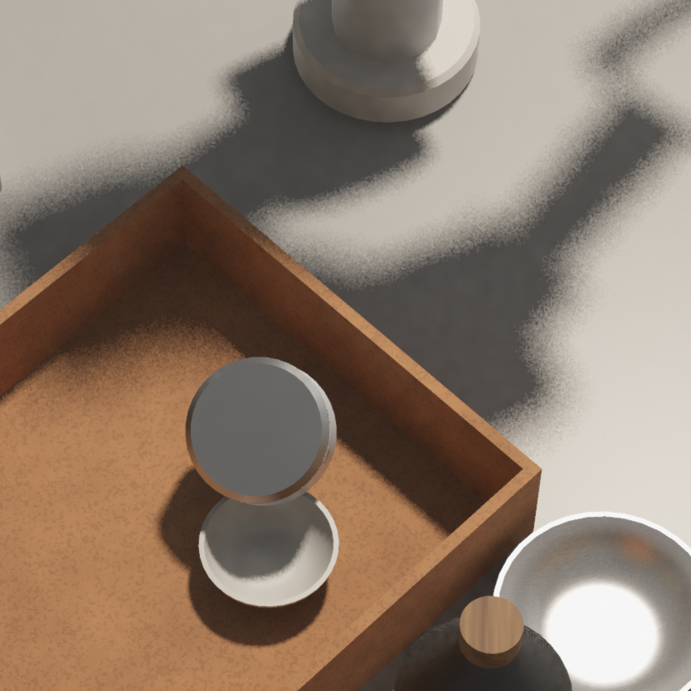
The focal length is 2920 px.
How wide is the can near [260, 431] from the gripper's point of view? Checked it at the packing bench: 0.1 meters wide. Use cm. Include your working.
Real size = 10.0 cm (given)
There's nothing to calculate: the width is 10.0 cm.
